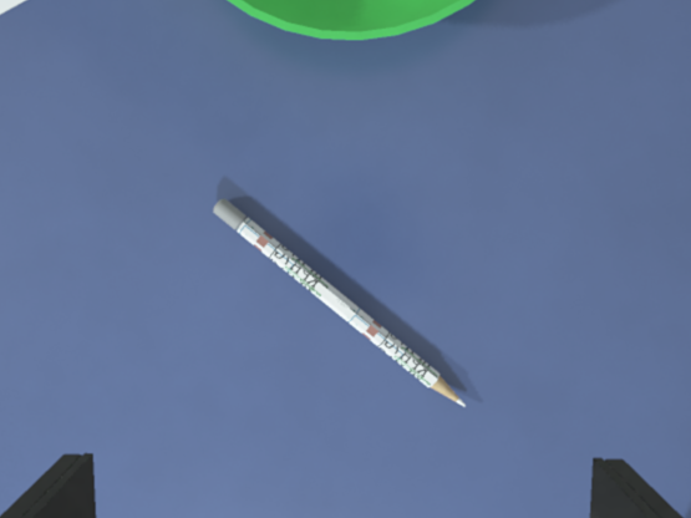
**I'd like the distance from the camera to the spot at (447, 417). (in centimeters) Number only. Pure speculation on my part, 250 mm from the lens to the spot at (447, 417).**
29.3

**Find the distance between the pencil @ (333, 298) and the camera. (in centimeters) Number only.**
28.2

